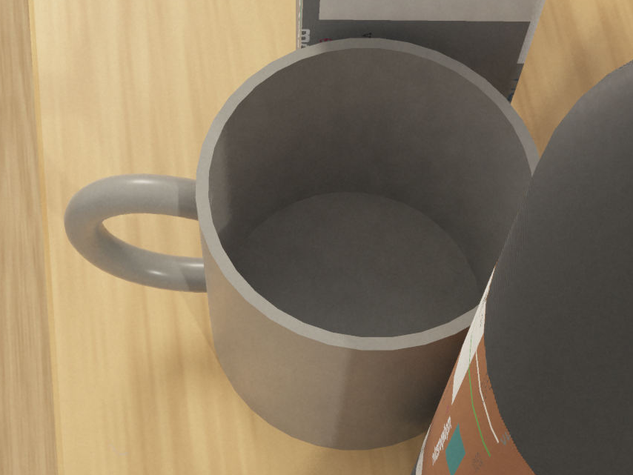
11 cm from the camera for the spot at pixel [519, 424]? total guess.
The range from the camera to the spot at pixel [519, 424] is 19.2 cm.
